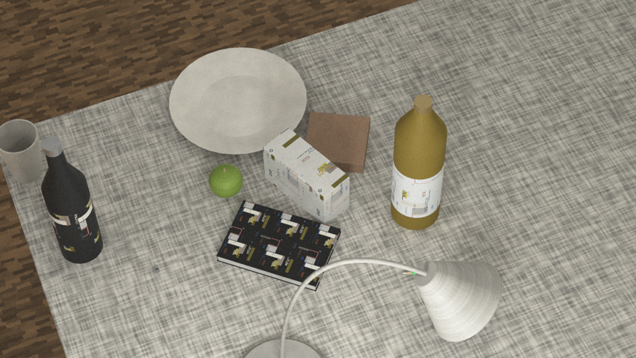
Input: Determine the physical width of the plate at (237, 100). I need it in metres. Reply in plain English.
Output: About 0.26 meters across.
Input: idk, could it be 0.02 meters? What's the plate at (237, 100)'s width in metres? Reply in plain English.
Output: Around 0.26 meters across.
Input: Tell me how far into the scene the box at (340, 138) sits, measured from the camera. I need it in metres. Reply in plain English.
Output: Around 2.44 meters.
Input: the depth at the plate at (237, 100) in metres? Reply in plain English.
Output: Roughly 2.53 meters.
